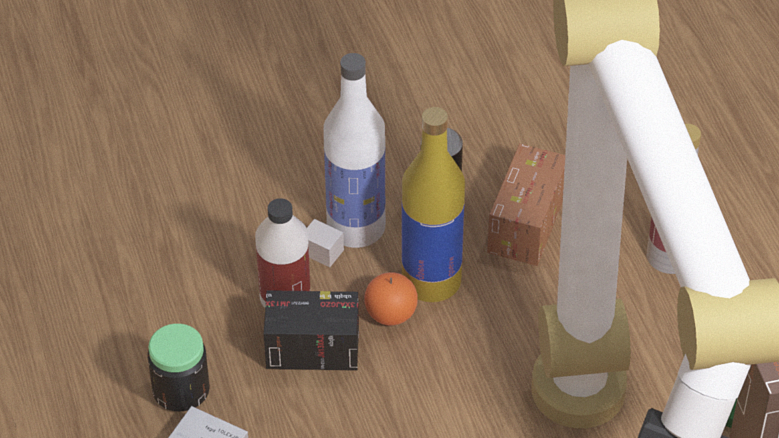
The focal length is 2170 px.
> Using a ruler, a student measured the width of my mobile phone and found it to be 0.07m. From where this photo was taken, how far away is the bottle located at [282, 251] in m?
2.63m
